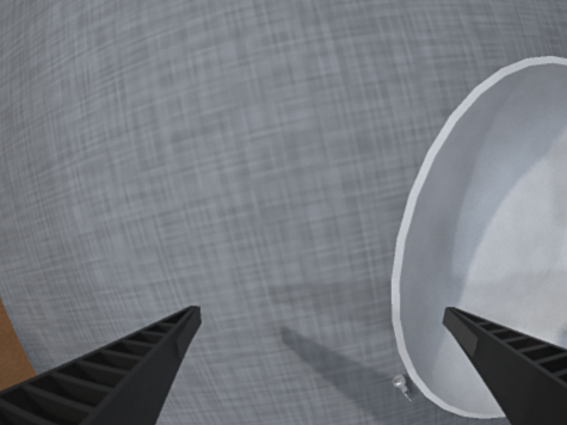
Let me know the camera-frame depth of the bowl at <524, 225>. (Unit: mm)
138 mm.
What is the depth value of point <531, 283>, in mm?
144 mm.
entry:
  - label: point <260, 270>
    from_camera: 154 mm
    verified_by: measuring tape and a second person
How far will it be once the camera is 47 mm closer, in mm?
107 mm.
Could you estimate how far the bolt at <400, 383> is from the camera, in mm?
154 mm.
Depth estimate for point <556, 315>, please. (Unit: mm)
137 mm.
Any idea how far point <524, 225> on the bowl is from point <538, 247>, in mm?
20 mm.
